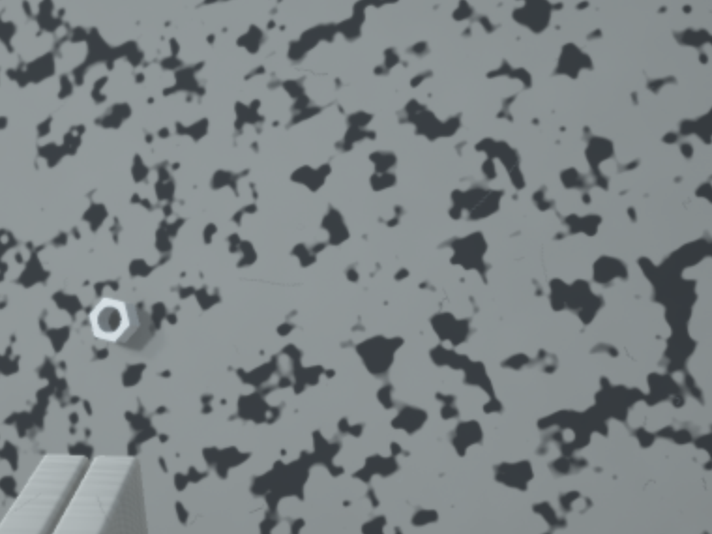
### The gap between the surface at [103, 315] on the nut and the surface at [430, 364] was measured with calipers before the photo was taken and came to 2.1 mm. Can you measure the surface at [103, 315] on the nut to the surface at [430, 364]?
That 2.1 mm doesn't fit this picture. I'd estimate 106 mm.

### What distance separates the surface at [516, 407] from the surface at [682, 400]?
44 mm.

